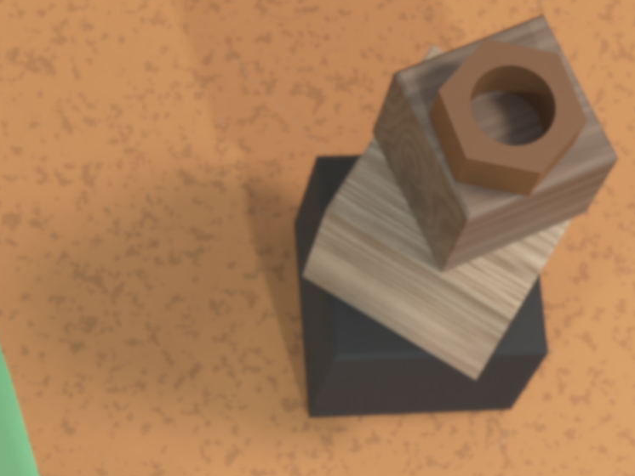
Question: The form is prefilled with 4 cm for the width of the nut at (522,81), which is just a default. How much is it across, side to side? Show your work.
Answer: Distance from the camera ≈ 56.5 cm
Edges: (454, 177), (559, 56)
Size in the image = √((559 - 454)² + (177 - 56)²) = 160 px
Focal length ≈ 2890 px
Physical size = distance from the camera · size in the image / focal length = 56.5 · 160 / 2890 = 3.1 cm
